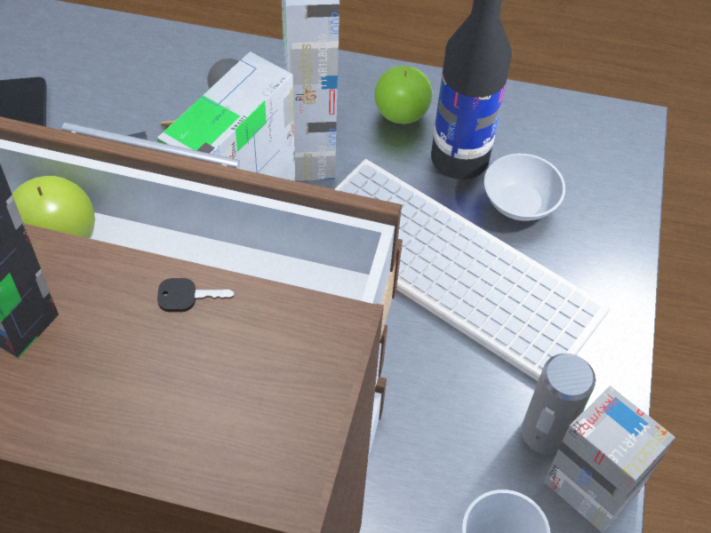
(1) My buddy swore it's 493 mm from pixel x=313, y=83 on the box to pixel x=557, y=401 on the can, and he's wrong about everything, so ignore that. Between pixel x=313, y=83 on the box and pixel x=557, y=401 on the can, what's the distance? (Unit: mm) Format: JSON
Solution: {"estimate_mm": 446}
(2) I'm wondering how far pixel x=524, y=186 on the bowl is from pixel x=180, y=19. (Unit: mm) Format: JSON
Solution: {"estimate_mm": 1388}
